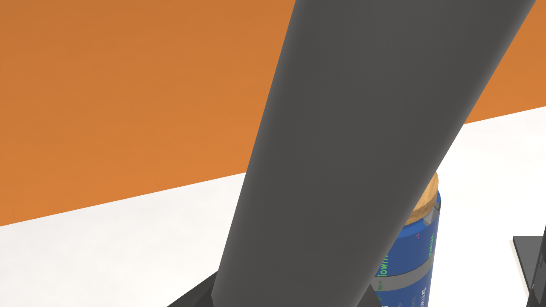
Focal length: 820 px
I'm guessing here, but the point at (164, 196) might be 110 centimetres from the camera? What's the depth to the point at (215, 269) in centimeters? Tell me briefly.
The camera is separated from the point at (215, 269) by 69.5 cm.
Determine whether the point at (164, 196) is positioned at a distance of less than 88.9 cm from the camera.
yes
